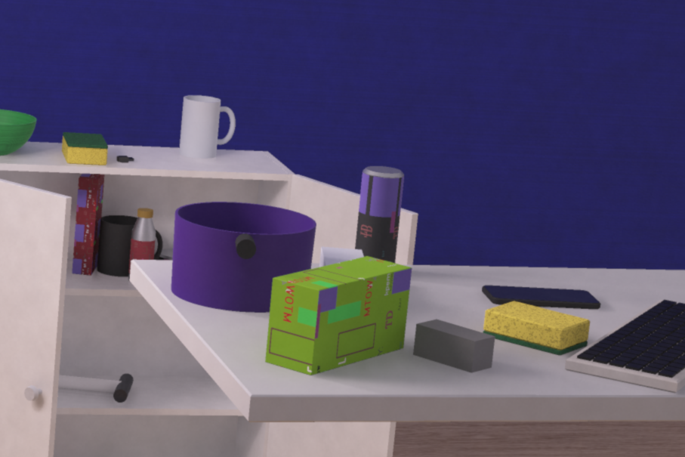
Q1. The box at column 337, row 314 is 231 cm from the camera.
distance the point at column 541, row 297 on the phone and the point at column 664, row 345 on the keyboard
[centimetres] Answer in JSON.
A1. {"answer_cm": 23}

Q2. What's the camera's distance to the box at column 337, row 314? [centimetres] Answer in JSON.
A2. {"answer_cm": 231}

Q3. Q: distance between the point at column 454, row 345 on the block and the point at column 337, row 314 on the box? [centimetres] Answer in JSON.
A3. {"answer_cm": 14}

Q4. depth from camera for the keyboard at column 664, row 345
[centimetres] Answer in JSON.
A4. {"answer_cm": 248}

